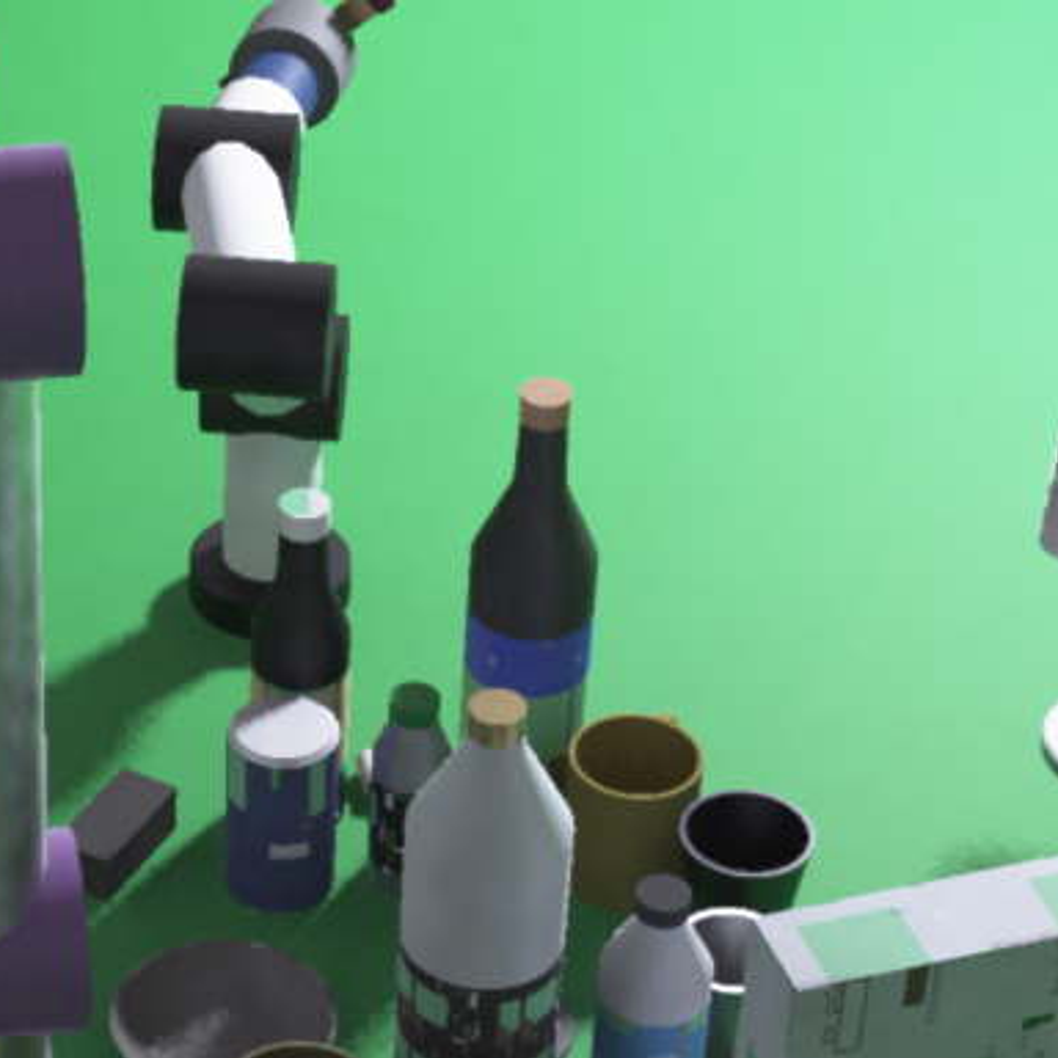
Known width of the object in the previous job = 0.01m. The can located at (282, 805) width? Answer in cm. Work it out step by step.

Distance from the camera ~ 235.4 cm
Edges: (228, 803), (335, 805)
Apparent size = sqrt((335 - 228)**2 + (805 - 803)**2) = 107 px
Focal length ~ 4030 px
Physical size = distance from the camera * apparent size / focal length = 235.4 * 107 / 4030 = 6.3 cm
